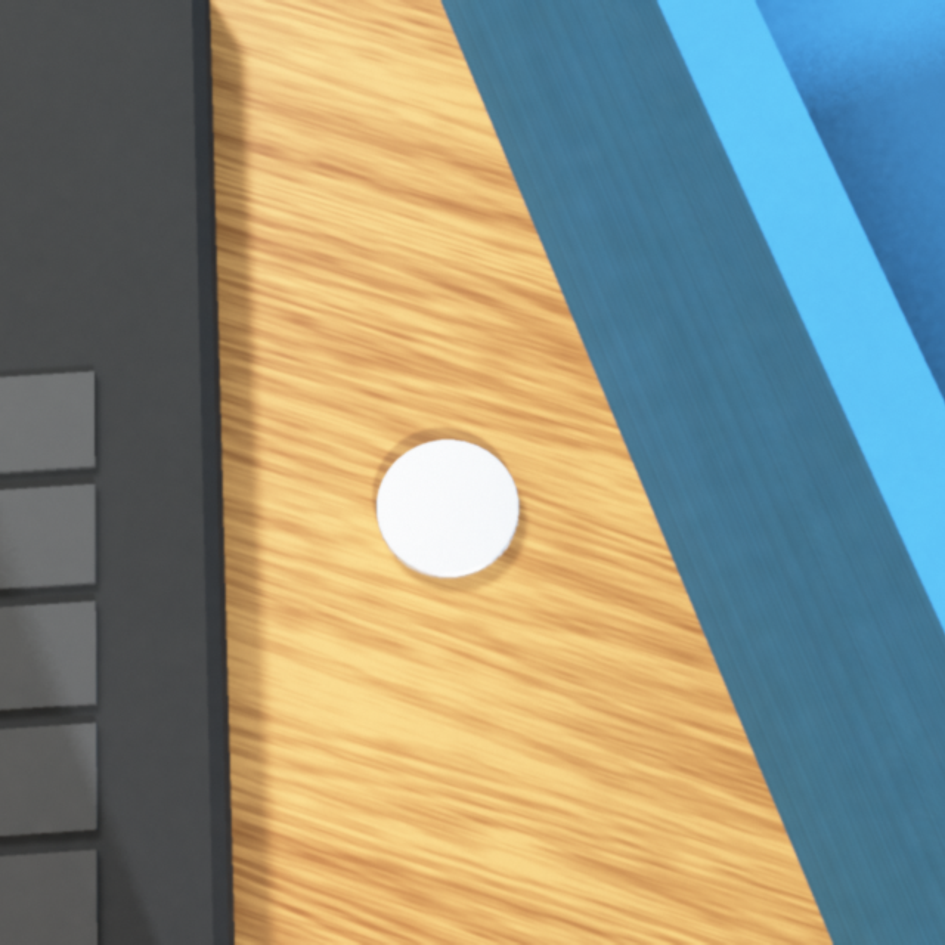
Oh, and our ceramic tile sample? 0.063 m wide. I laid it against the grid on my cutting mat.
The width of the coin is 0.023 m.
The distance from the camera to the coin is 0.335 m.
